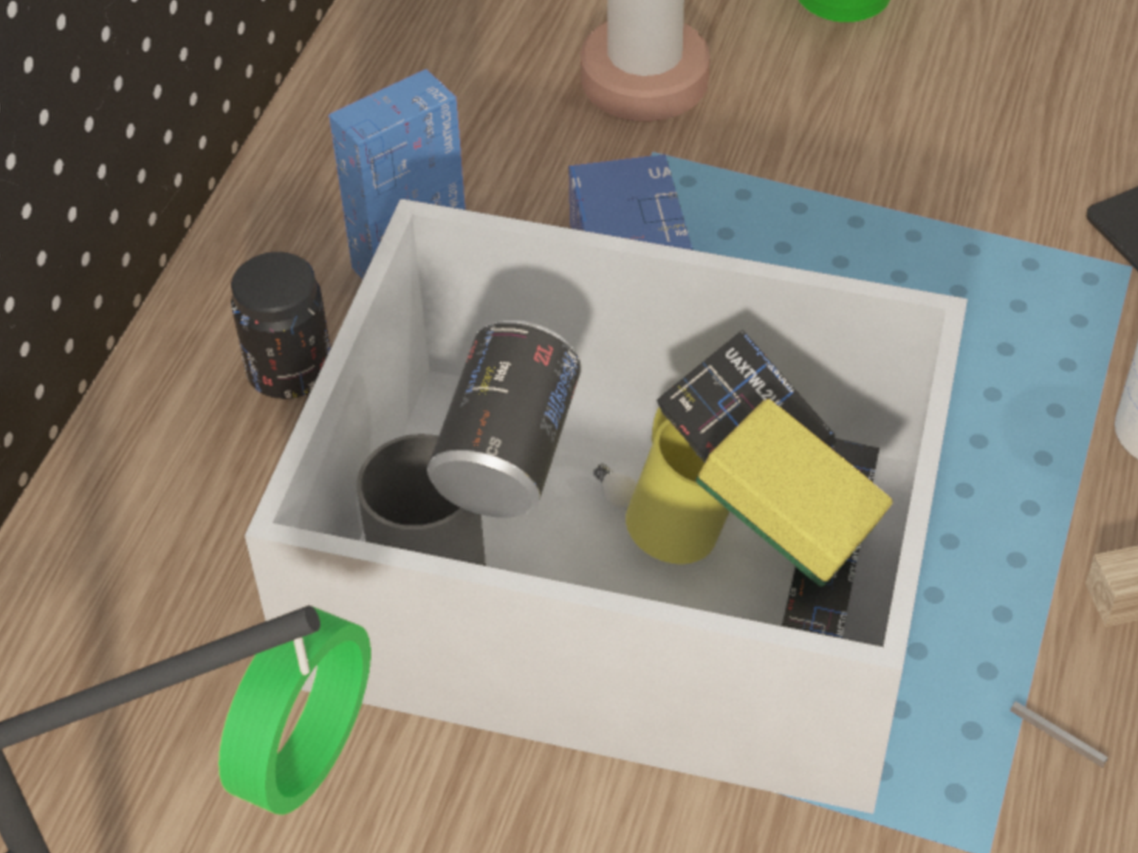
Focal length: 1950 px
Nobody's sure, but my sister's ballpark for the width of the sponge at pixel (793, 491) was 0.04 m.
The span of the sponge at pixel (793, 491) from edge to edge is 0.07 m.
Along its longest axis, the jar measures 0.11 m.
